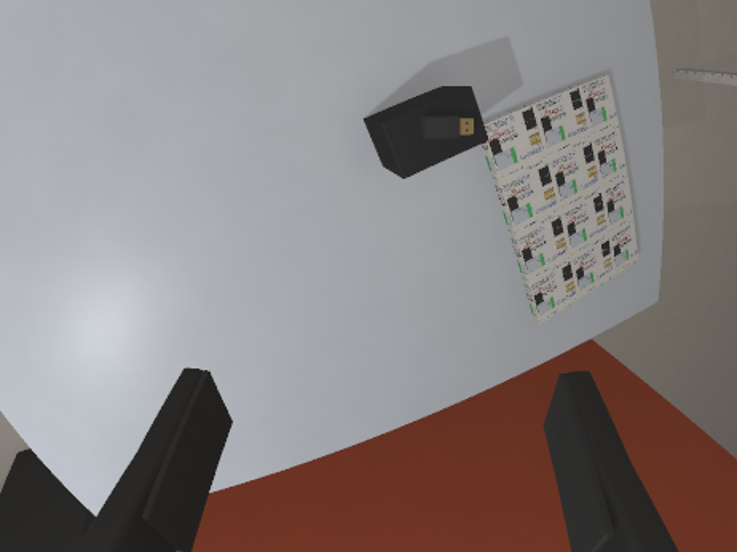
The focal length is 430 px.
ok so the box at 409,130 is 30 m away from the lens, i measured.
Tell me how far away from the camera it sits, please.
Roughly 29.6 cm. The 30 m figure must have the wrong number or unit.
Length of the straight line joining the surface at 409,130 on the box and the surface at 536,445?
Looks like 53.6 cm.
